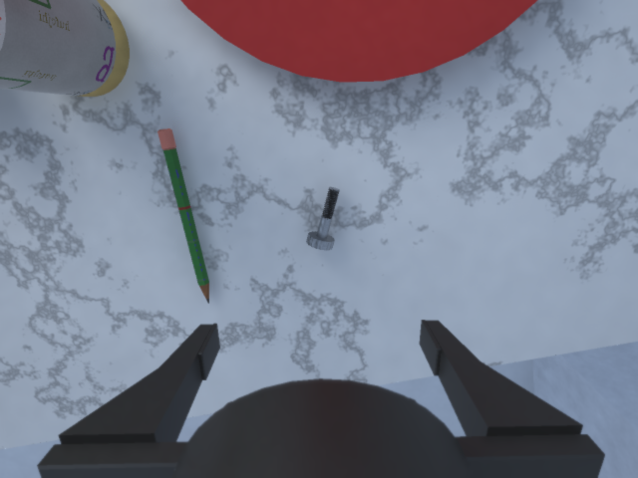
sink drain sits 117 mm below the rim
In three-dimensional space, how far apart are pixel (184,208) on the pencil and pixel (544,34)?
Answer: Around 251 mm.
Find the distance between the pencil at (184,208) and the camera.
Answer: It's roughly 237 mm from the lens.
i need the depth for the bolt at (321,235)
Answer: The camera is 237 mm from the bolt at (321,235).
